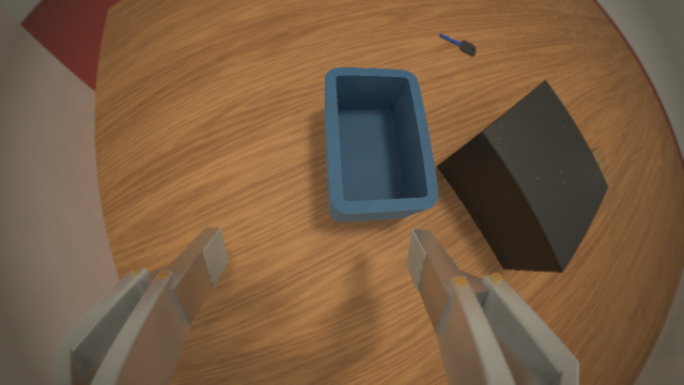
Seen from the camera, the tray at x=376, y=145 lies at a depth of 204 mm.
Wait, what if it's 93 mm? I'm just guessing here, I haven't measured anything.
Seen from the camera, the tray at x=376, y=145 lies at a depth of 204 mm.
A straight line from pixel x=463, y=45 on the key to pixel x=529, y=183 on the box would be 191 mm long.
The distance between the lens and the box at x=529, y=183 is 133 mm.
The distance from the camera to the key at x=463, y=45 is 238 mm.
